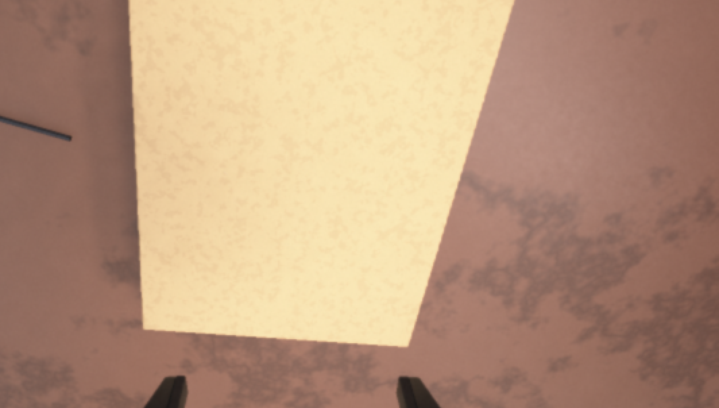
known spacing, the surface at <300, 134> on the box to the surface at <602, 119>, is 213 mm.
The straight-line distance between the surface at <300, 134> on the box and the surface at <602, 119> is 213 mm.
